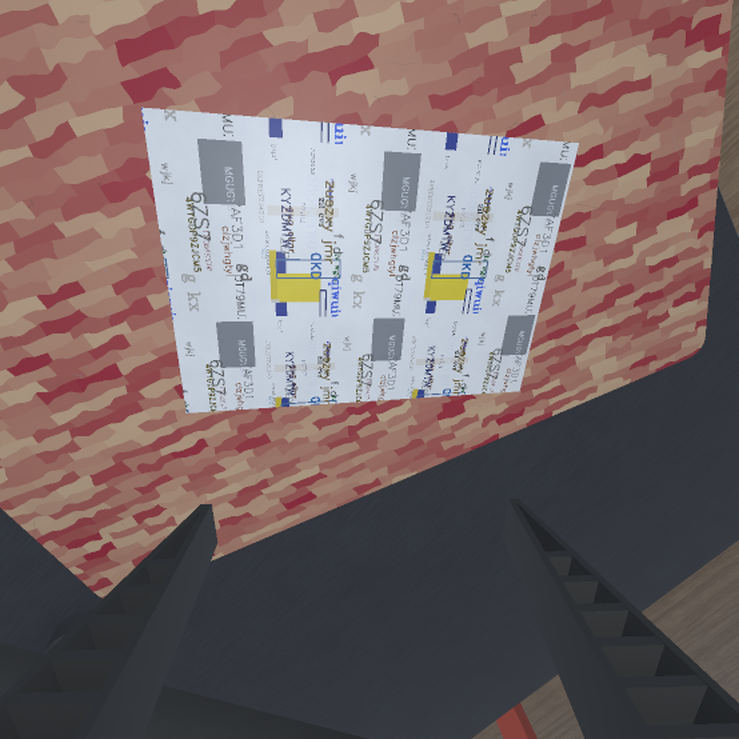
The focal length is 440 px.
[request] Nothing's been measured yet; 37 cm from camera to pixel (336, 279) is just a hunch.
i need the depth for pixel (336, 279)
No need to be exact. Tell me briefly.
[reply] 33 cm, roughly.
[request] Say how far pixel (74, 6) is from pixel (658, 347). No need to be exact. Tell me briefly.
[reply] About 51 cm.
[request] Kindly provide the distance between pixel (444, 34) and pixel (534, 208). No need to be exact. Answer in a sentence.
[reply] I get 13 cm.
